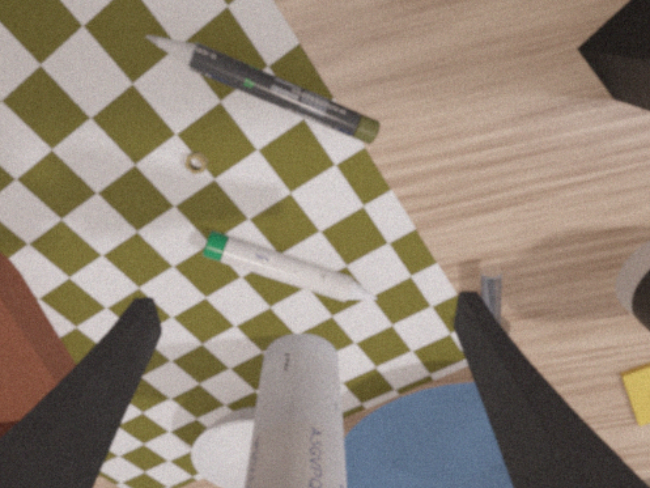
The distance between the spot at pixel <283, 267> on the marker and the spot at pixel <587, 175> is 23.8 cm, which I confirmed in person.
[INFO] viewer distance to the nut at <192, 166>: 28.1 cm
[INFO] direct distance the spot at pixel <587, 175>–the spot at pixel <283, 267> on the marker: 23.8 cm
